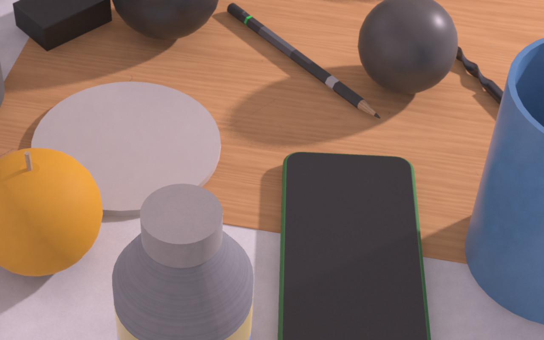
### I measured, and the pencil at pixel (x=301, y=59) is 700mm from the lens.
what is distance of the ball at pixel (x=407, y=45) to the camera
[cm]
64.4 centimeters.

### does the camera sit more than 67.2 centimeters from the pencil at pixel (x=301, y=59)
Yes.

